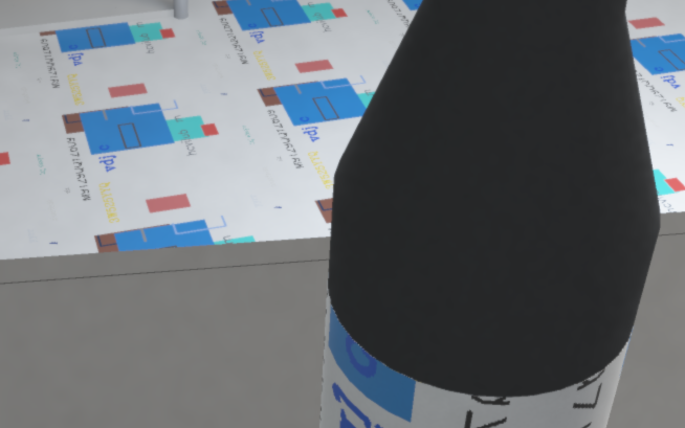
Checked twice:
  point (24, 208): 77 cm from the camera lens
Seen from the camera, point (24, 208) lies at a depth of 77 cm.
